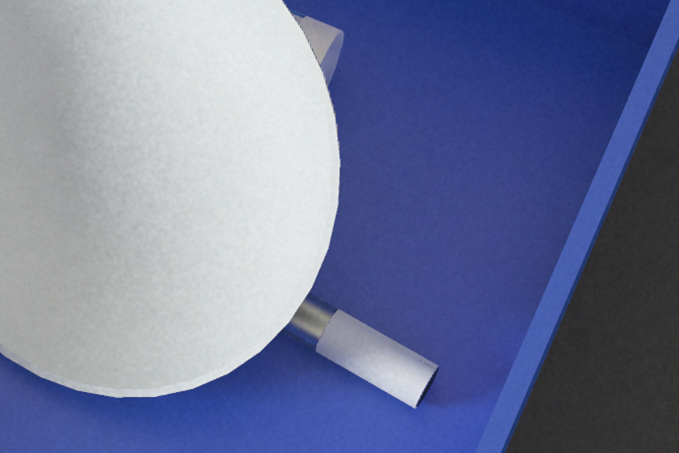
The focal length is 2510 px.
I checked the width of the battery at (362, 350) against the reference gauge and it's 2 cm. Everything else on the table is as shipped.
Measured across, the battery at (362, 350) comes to 2 cm.
